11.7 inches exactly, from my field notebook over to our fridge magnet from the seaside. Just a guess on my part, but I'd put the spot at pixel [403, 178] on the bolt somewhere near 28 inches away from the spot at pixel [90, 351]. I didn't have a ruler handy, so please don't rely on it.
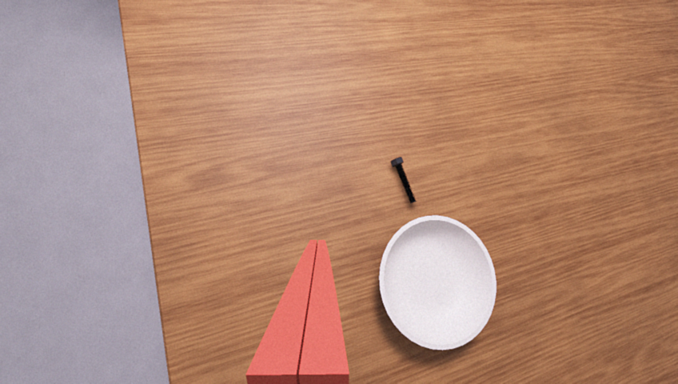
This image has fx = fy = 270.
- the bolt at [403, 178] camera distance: 8.3 inches
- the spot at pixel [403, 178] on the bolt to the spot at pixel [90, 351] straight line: 33.9 inches
